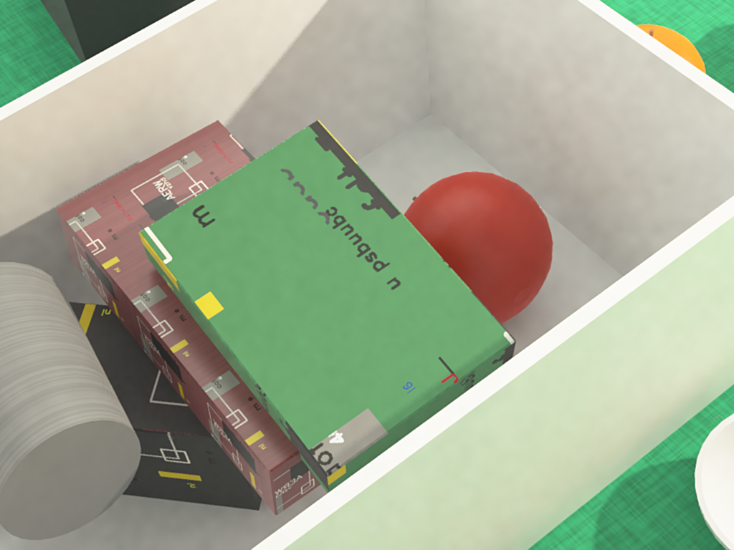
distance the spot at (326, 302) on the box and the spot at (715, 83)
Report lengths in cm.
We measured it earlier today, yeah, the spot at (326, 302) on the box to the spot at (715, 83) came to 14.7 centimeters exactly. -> 14.7 centimeters.
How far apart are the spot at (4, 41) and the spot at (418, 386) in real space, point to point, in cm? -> 36.6 centimeters.
